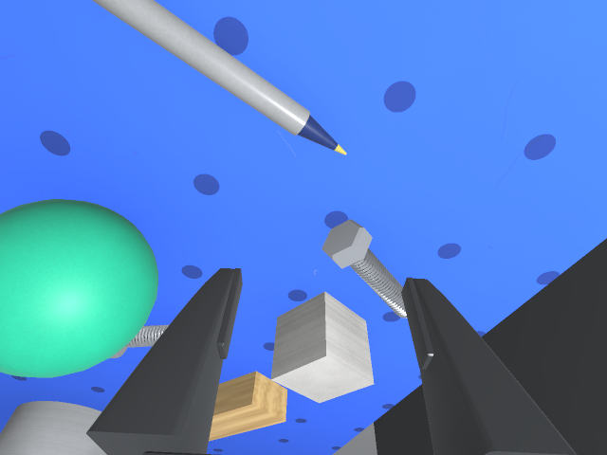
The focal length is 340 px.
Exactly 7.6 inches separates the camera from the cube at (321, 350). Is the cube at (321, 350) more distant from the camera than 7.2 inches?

yes

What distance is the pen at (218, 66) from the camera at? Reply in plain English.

The camera is separated from the pen at (218, 66) by 4.8 inches.

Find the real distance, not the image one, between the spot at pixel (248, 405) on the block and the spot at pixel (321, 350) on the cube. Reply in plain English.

The 3D distance between the spot at pixel (248, 405) on the block and the spot at pixel (321, 350) on the cube comes to 5 inches.

